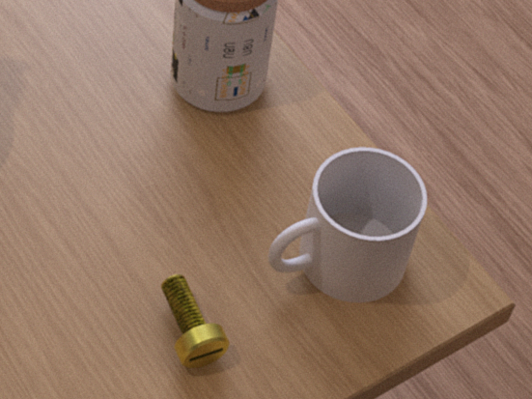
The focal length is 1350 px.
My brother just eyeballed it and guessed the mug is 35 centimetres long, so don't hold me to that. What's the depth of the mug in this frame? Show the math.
Actual span ≈ 11.6 cm
Edges: (322, 291), (387, 152)
Span in pixels = √((387 - 322)² + (291 - 152)²) = 153 px
Depth = focal length · actual span / span in pixels = 1350 · 11.6 / 153 = 102.4 cm
